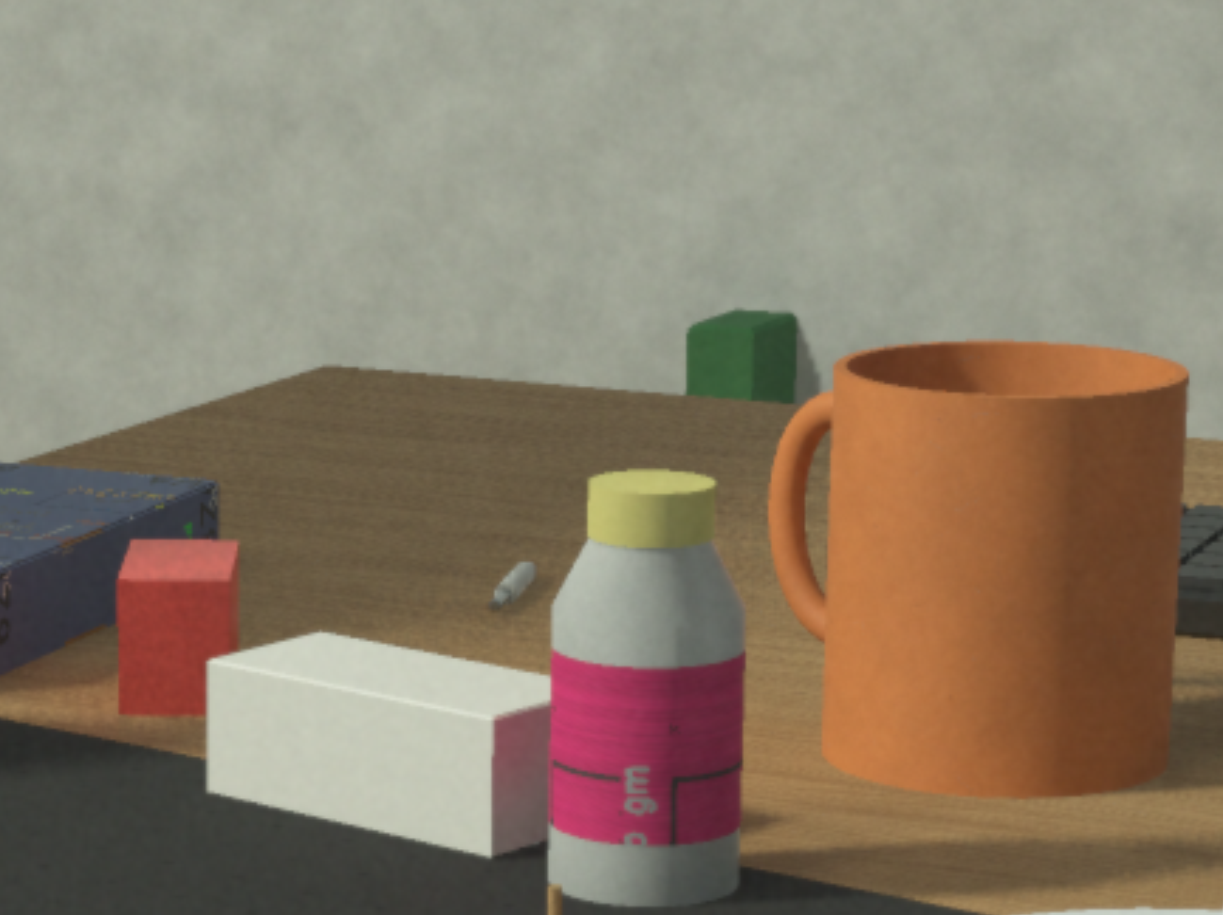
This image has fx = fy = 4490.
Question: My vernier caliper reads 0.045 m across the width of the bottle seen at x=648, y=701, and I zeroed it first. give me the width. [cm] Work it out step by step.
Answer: Physical size ~ 4.5 cm (from the question)
So the width is 4.5 cm.
